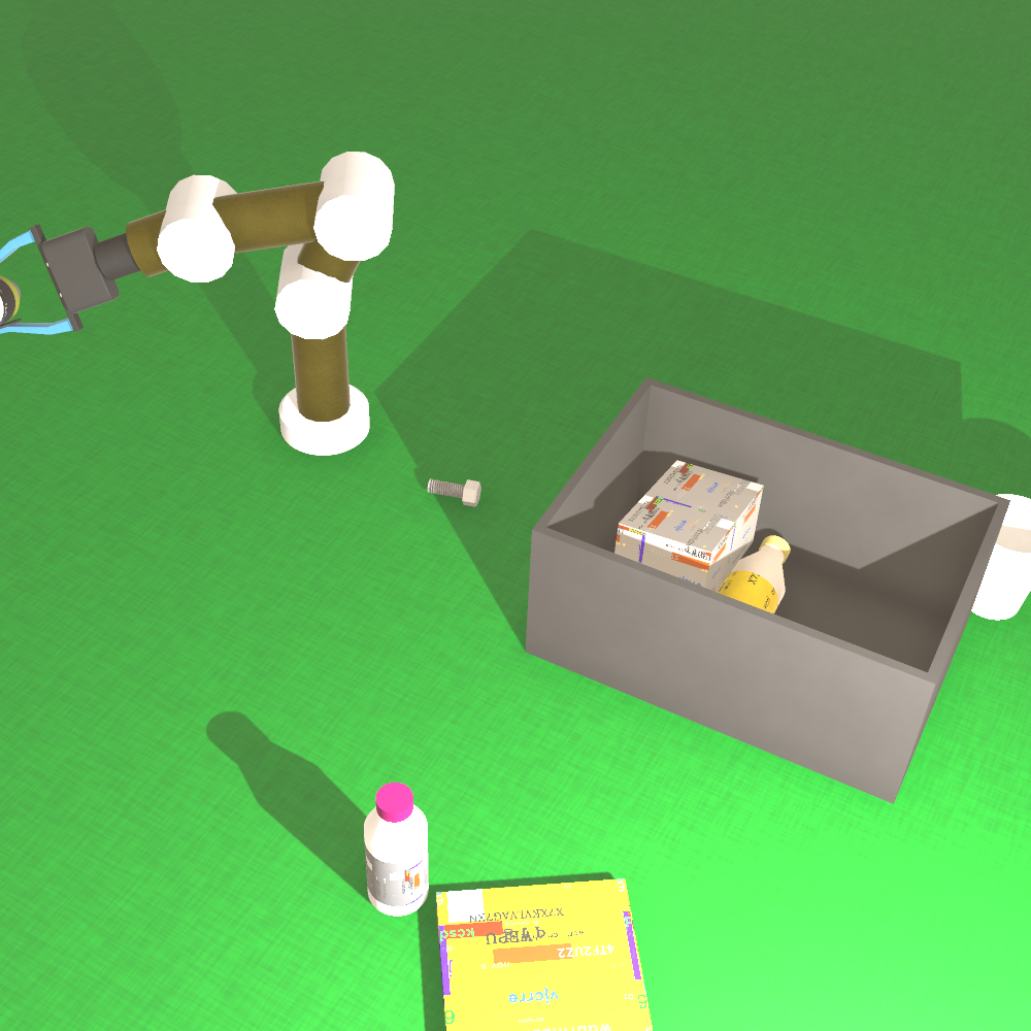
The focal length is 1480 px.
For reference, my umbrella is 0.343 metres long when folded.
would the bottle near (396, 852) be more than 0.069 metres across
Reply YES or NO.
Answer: NO.
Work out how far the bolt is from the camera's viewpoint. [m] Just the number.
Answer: 1.626
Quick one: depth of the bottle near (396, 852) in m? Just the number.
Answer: 1.197
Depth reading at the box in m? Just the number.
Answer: 1.43
